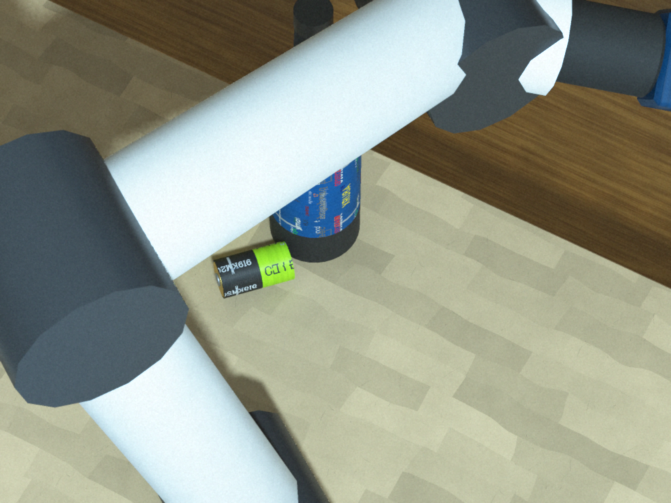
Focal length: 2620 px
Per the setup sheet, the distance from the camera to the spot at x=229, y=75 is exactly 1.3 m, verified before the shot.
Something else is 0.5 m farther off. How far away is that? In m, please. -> 1.8 m
